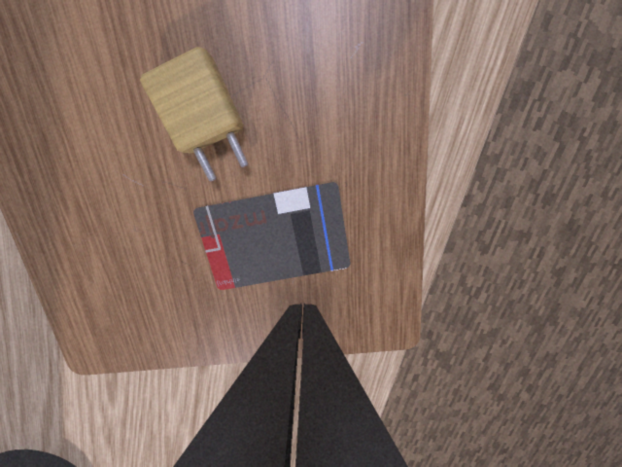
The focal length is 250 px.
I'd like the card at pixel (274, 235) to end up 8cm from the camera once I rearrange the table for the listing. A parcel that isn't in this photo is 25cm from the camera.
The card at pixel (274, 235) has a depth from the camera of 15.1cm.
